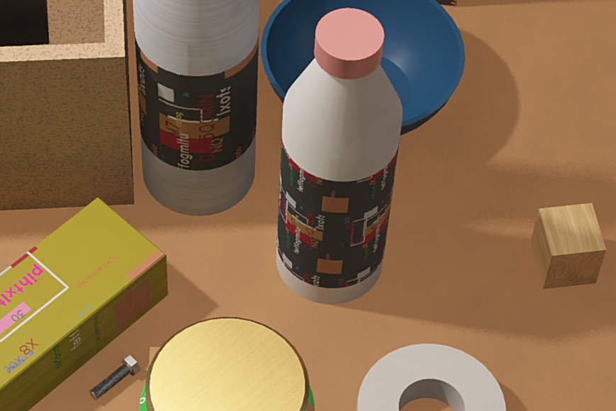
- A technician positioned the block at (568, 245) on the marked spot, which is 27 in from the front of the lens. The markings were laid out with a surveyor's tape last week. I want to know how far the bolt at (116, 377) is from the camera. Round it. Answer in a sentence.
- Seen from the camera, the bolt at (116, 377) lies at a depth of 26 in.
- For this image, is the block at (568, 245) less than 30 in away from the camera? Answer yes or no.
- Yes.
